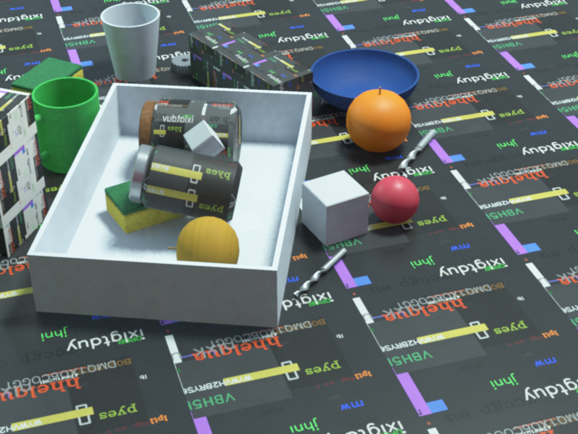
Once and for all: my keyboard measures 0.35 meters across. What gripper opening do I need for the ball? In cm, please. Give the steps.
Distance ≈ 133.4 cm
Edges: (378, 182), (412, 216)
Apparent span = √((412 − 378)² + (216 − 182)²) = 48 px
Focal length ≈ 1150 px
Real span = distance × apparent span / focal length = 133.4 × 48 / 1150 = 5.6 cm
